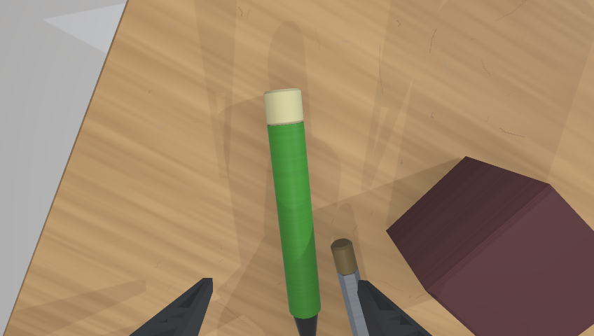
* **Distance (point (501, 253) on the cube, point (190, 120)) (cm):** 12.6
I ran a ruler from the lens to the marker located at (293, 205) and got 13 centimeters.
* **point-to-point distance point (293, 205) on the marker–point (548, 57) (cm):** 12.8
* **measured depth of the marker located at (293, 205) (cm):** 13
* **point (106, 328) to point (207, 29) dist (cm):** 16.4
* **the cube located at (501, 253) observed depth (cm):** 9.6
